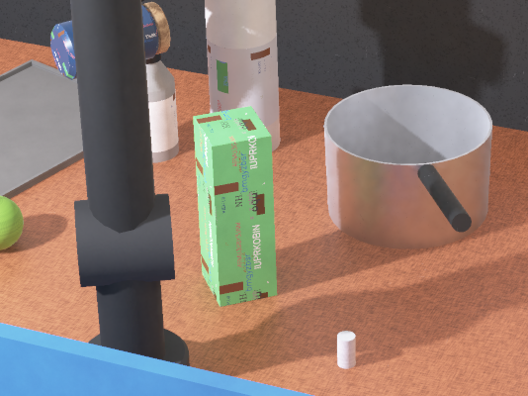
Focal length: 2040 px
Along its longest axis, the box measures 0.22 m.
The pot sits 2.35 m from the camera.
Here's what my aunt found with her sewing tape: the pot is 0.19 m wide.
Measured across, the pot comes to 0.19 m.
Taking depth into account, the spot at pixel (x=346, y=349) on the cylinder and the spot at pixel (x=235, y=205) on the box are 0.2 m apart.
